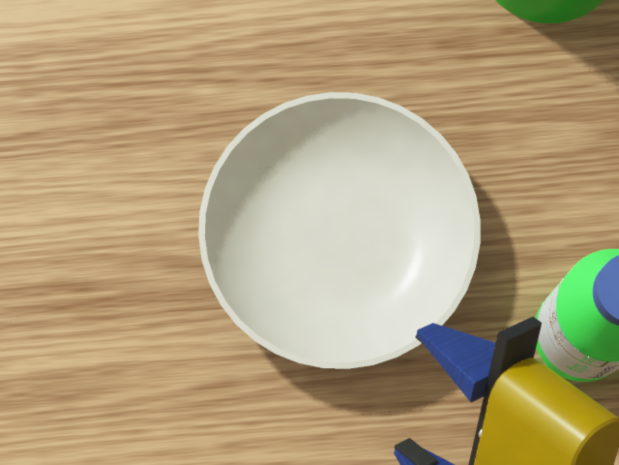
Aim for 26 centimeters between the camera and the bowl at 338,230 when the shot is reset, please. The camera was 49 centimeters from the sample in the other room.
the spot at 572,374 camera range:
81 centimeters
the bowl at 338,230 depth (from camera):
84 centimeters
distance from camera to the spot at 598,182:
85 centimeters
